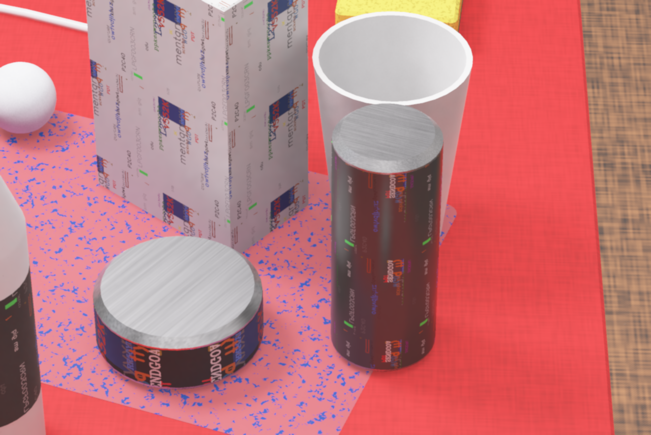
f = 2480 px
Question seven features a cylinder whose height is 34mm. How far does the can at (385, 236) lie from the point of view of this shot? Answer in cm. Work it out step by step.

Actual size ≈ 13.9 cm
Edges: (385, 371), (387, 103)
Size in the image = √((387 - 385)² + (371 - 103)²) = 268 px
Depth = focal length × actual size / size in the image = 2480 × 13.9 / 268 = 128.6 cm
